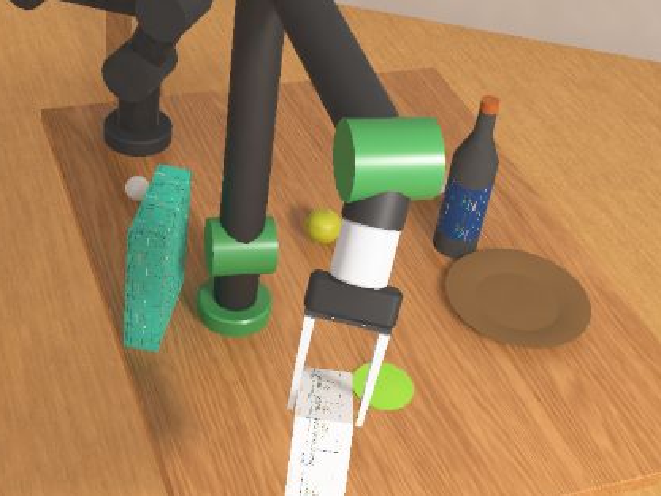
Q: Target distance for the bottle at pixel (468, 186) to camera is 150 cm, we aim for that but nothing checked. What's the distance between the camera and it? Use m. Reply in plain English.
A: The depth at the bottle at pixel (468, 186) is 1.94 m.
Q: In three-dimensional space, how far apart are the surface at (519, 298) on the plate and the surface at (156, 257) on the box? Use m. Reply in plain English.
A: The segment joining the surface at (519, 298) on the plate and the surface at (156, 257) on the box has a length of 0.65 m.
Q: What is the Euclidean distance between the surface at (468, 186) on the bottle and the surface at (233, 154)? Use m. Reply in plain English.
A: Going straight from the surface at (468, 186) on the bottle to the surface at (233, 154) covers 0.47 m.
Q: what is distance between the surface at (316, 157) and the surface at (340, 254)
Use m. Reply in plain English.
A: The 3D distance between the surface at (316, 157) and the surface at (340, 254) comes to 0.97 m.
